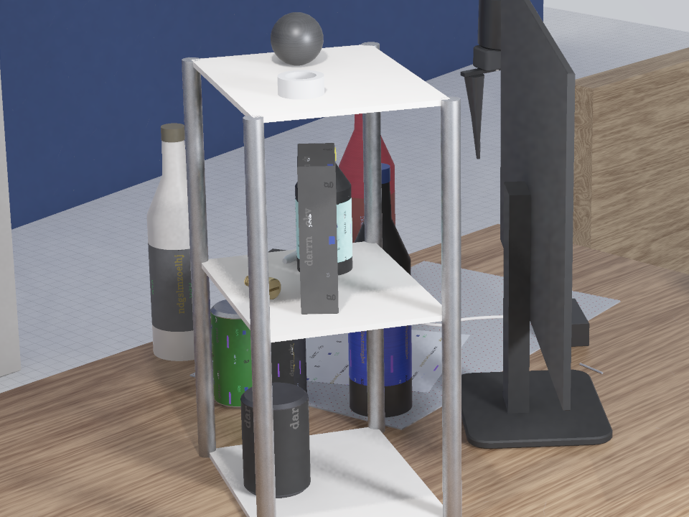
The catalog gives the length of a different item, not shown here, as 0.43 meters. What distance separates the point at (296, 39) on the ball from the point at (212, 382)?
0.43 meters.
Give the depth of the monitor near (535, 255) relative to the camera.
2.52 meters.
